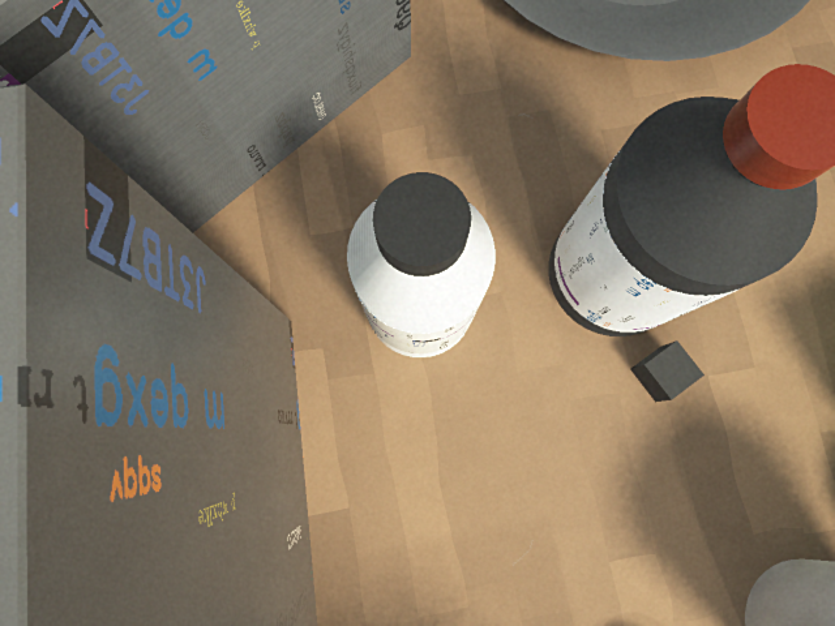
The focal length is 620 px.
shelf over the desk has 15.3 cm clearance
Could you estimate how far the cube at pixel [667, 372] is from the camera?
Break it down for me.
Real size ≈ 2.5 cm
Endpoints: (645, 388), (688, 356)
Size in pixels = √((688 - 645)² + (388 - 356)²) = 54 px
Depth = focal length · real size / size in pixels = 620 · 2.5 / 54 = 28.7 cm
